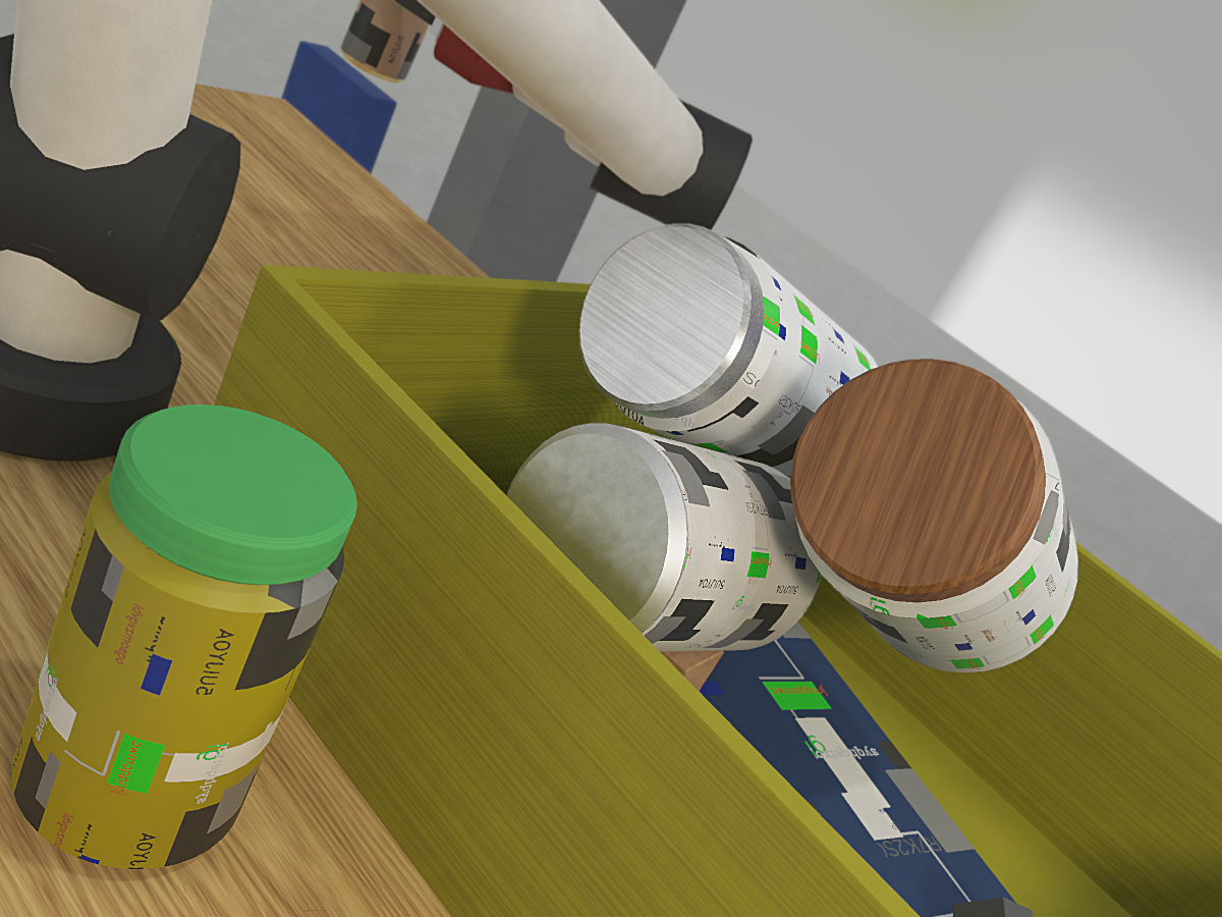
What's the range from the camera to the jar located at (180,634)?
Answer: 11.7 in
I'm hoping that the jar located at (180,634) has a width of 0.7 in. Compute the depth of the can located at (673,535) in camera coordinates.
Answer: 14.7 in
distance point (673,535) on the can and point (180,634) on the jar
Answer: 5.8 in
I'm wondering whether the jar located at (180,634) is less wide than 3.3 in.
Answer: yes
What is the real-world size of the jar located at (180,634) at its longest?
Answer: 5.1 in
